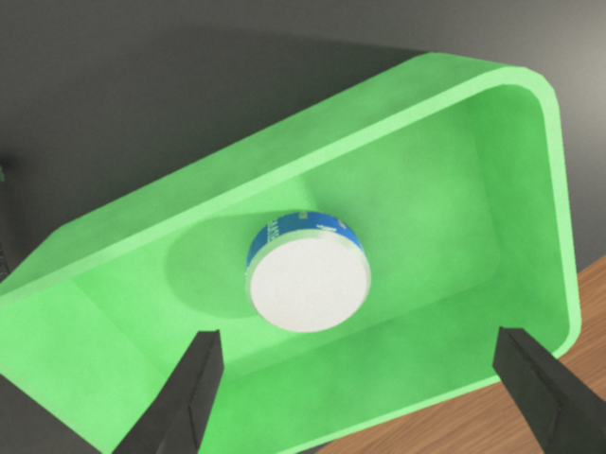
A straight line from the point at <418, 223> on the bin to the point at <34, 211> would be 26.3 cm long.
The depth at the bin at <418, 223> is 27.6 cm.
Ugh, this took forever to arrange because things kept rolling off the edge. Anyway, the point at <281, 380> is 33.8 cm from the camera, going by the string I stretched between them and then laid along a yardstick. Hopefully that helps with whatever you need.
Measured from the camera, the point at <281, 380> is 33.8 cm away.
